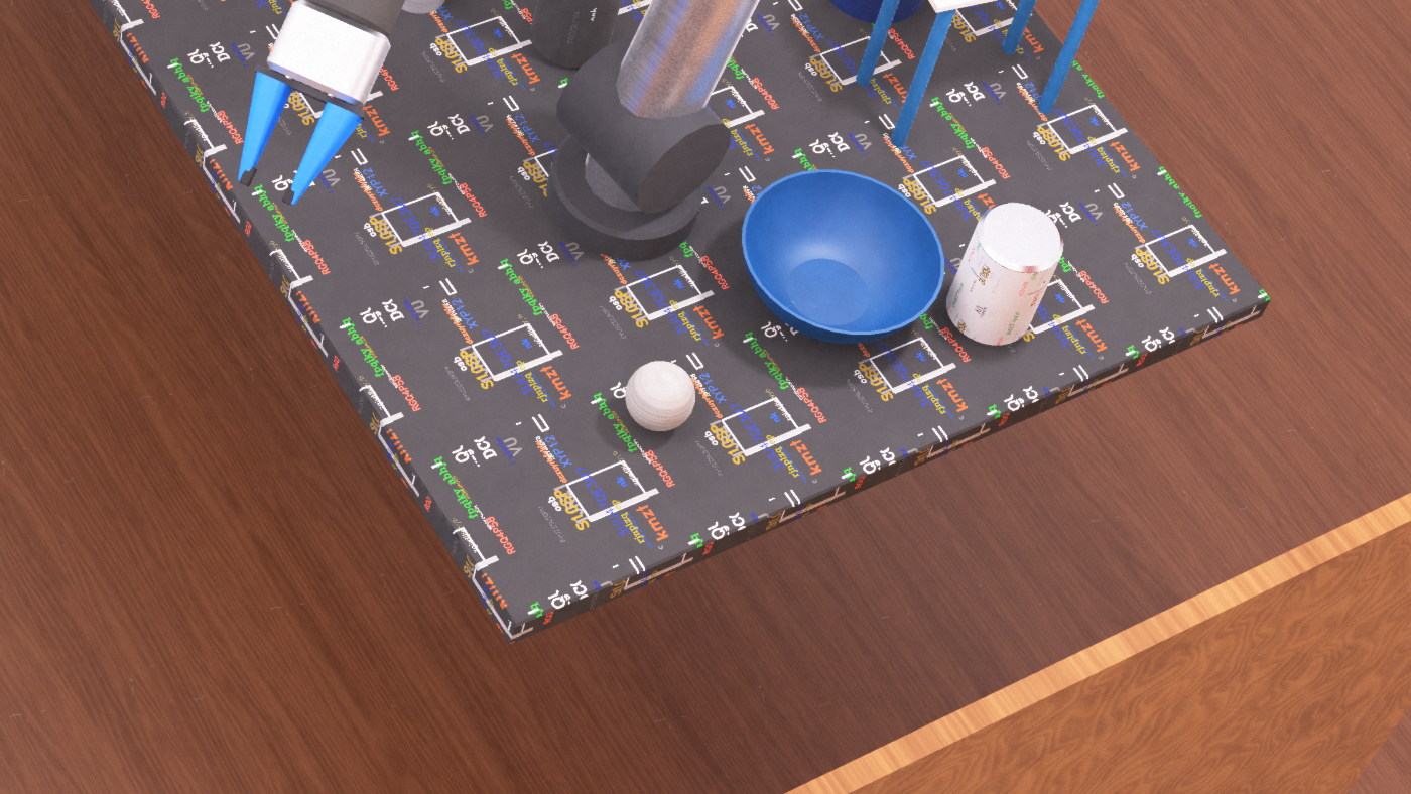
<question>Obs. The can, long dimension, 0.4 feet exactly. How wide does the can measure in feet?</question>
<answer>0.2</answer>
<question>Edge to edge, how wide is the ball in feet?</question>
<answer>0.2</answer>
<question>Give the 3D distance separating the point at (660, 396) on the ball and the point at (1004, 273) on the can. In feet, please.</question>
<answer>1</answer>
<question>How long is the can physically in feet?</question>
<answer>0.4</answer>
